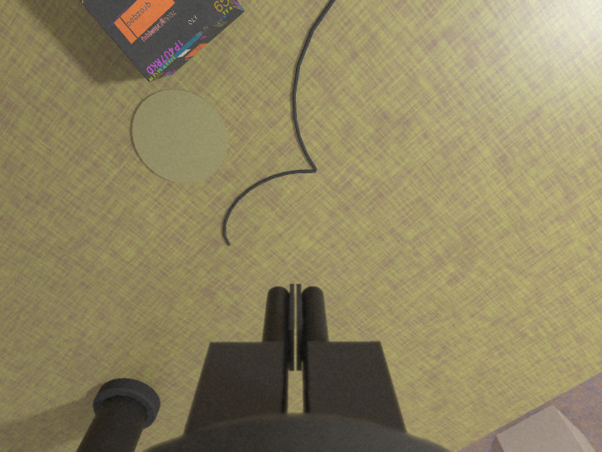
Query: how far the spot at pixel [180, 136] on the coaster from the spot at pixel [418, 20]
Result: About 25.5 cm
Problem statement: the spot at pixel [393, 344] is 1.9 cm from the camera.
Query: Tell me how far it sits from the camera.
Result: 1.9 cm can't be right. It looks like about 53.4 cm.
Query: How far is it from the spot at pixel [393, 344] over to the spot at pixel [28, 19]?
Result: About 54 cm
